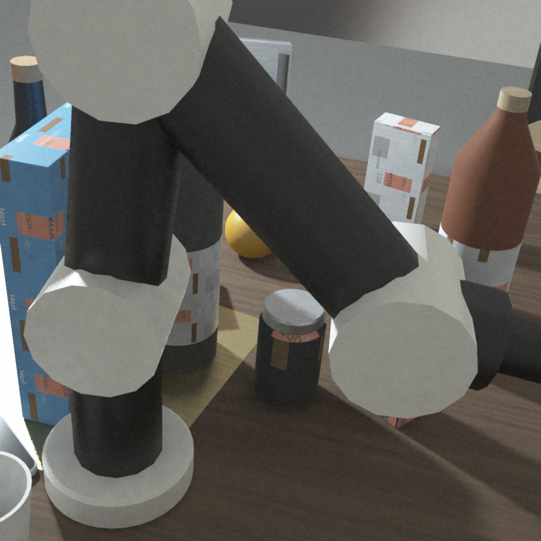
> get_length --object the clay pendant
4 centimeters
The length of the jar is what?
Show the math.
Depth: about 80.2 cm
Opposite edges: (285, 408), (295, 289)
Apparent span = sqrt((295 - 285)^2 + (408 - 289)^2) = 119 px
Focal length: about 780 px
True span = depth * apparent span / focal length = 80.2 * 119 / 780 = 12.2 cm
